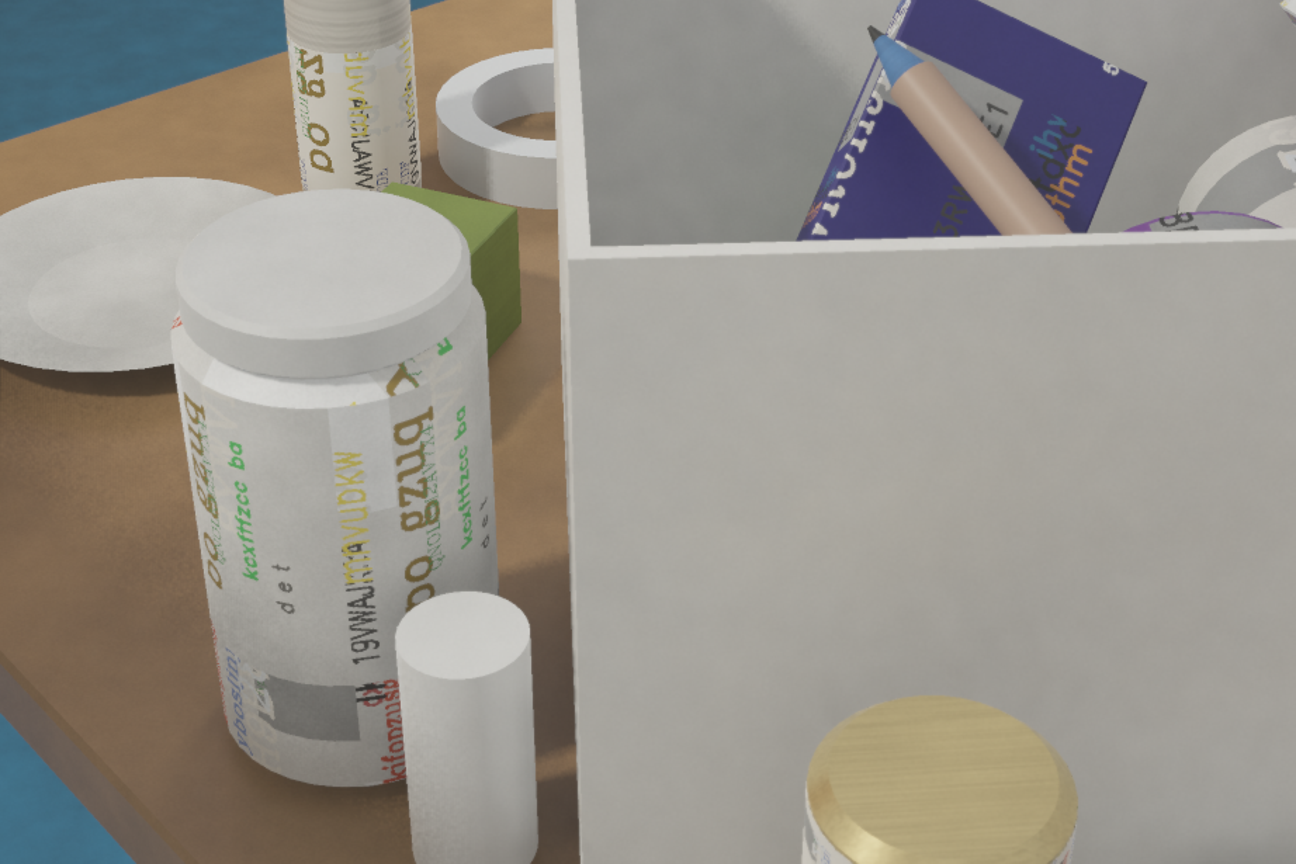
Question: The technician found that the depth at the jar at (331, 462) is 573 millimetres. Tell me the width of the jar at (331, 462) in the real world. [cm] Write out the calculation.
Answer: Distance ≈ 57.3 cm, as given
Endpoints: (193, 495), (492, 480)
Size in the image = √((492 − 193)² + (495 − 480)²) = 299 px
Focal length ≈ 2110 px
Physical size = distance × size in the image ÷ focal length = 57.3 × 299 ÷ 2110 = 8.1 cm
